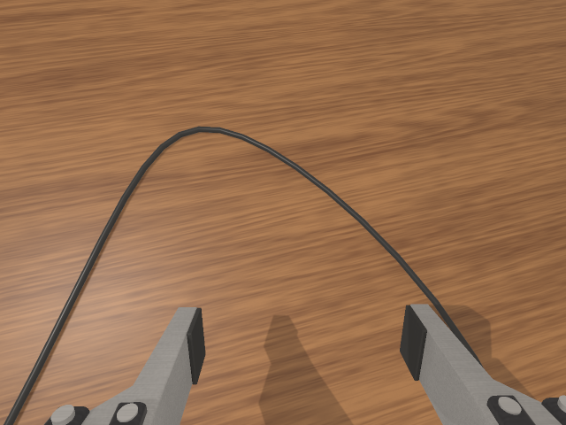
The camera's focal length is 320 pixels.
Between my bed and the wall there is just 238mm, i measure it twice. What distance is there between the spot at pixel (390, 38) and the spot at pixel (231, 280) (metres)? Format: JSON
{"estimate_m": 0.248}
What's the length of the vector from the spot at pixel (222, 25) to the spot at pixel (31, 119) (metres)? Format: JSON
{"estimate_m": 0.163}
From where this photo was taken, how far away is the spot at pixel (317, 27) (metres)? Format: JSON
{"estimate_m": 0.277}
